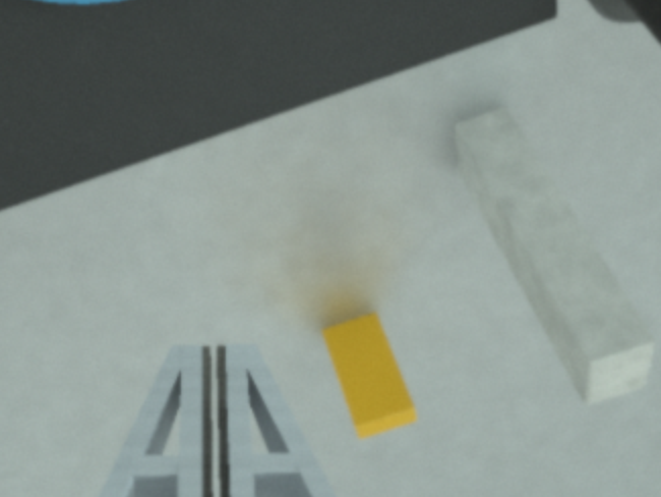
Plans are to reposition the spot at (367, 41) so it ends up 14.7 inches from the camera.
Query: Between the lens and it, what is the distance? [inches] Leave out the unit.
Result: 21.3
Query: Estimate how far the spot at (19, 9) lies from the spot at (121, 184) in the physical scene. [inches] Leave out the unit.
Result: 51.3
